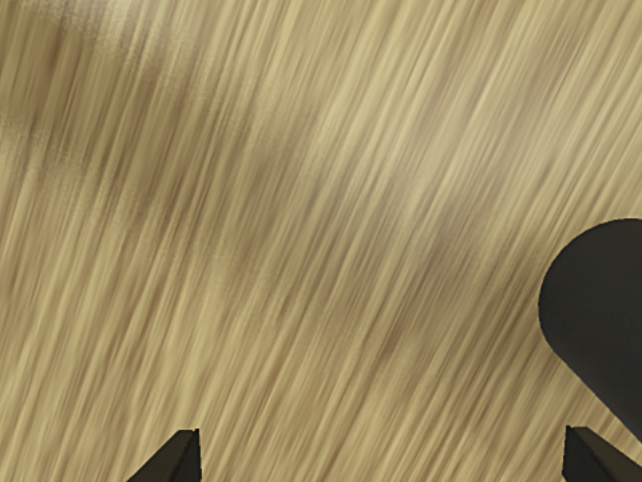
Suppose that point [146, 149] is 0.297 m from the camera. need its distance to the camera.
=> 0.297 m
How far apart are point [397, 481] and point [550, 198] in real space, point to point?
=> 0.208 m
